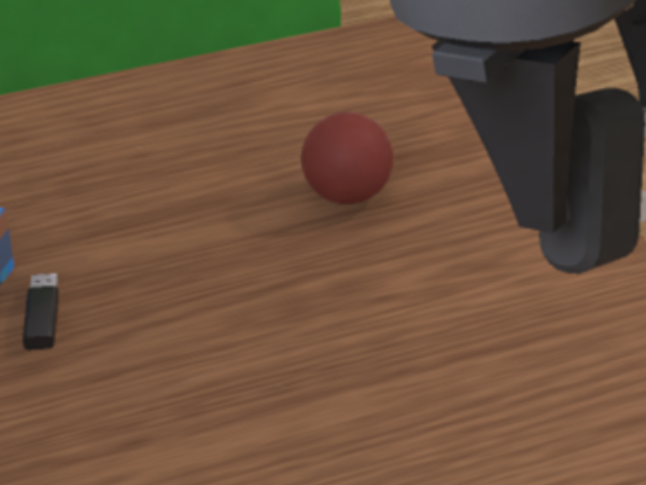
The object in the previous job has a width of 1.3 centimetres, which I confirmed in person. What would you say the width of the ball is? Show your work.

Depth: about 110.7 cm
Endpoints: (302, 158), (392, 158)
Size in pixels = 392 - 302 = 90 px
Focal length: about 2230 px
Actual size = depth * size in pixels / focal length = 110.7 * 90 / 2230 = 4.5 cm
